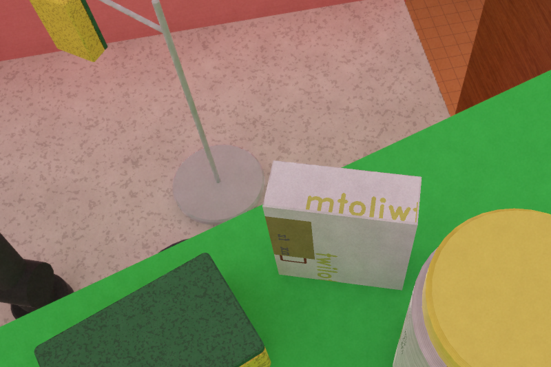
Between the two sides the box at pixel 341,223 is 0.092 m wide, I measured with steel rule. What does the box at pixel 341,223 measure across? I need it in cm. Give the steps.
True size = 9.2 cm (from the question)
Answer: 9.2 cm
